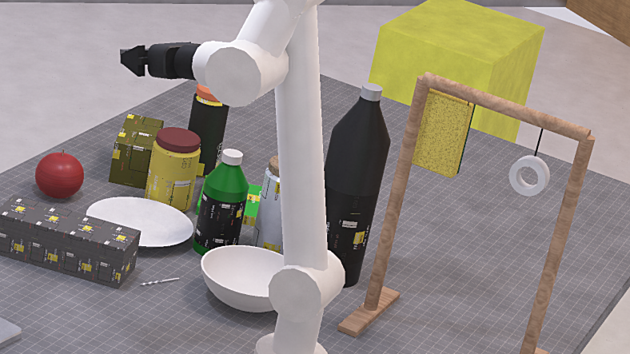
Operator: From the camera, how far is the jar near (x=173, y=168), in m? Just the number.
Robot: 2.61
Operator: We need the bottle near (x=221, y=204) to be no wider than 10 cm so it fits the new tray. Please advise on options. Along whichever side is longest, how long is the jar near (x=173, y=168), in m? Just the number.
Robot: 0.12
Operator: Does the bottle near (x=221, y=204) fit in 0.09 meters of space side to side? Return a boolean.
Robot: True
